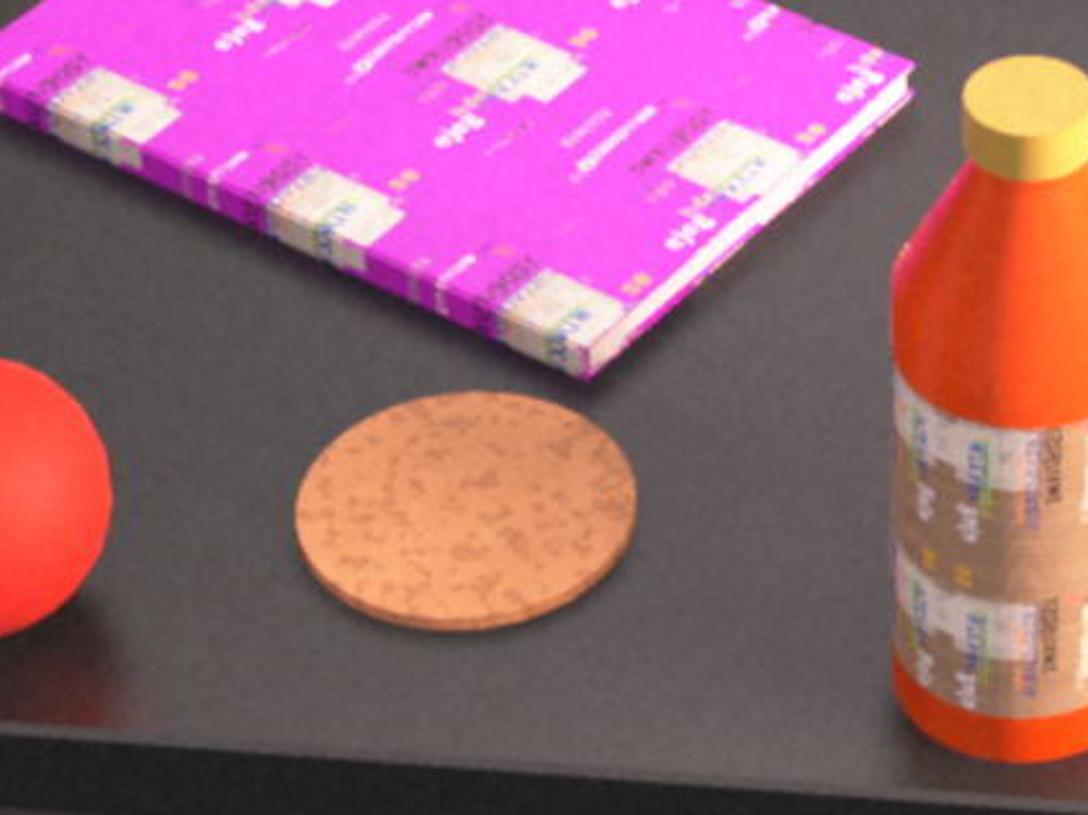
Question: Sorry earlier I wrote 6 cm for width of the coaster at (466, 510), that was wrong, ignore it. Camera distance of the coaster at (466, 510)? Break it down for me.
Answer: Real span ≈ 8.6 cm
Endpoints: (297, 511), (634, 511)
Span in pixels = 634 - 297 = 337 px
Focal length ≈ 4760 px
Depth = focal length · real span / span in pixels = 4760 · 8.6 / 337 = 121.5 cm
